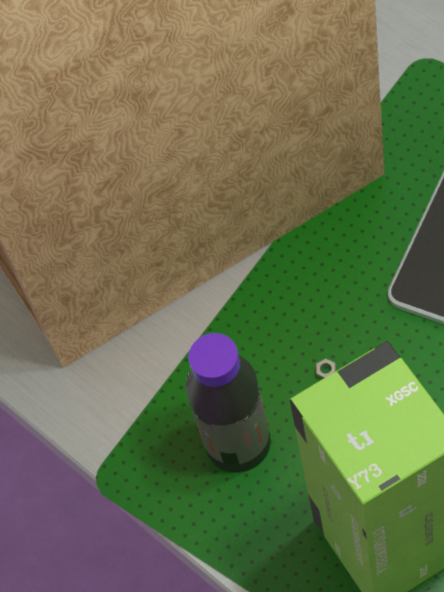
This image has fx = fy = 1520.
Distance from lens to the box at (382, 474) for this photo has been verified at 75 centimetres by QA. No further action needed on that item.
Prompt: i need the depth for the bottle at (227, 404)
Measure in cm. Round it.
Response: 87 centimetres

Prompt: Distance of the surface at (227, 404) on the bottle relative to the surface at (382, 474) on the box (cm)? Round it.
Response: 15 centimetres

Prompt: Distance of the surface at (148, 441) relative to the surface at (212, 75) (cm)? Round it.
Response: 25 centimetres

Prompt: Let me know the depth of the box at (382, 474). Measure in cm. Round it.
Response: 75 centimetres

